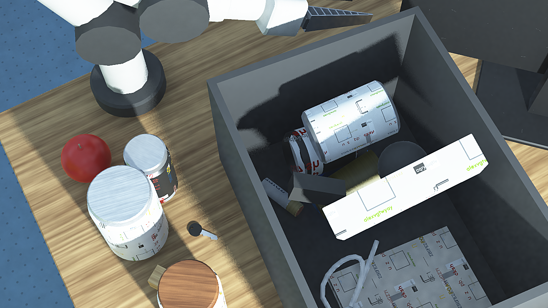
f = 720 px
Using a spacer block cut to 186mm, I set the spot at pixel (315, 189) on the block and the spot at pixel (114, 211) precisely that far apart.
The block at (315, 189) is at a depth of 634mm.
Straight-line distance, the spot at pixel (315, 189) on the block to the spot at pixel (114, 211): 186mm.
